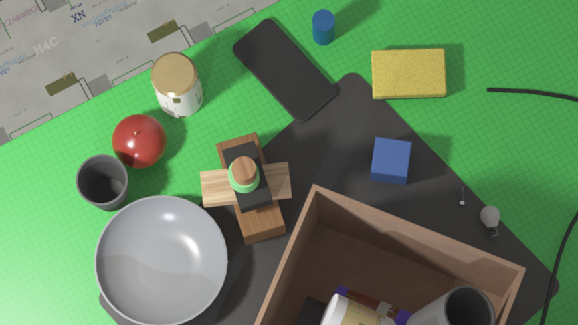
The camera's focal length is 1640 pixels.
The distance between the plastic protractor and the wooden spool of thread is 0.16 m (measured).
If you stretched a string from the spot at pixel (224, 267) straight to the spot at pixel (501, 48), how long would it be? The distance is about 0.53 m.
